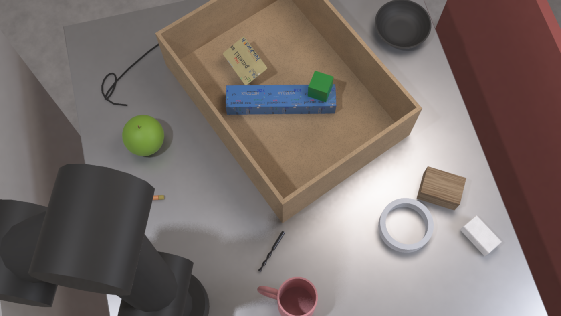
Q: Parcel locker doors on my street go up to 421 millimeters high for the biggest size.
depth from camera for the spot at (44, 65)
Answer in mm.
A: Close to 2341 millimeters.
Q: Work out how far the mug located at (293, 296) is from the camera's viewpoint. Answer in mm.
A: Its depth is about 1126 millimeters.
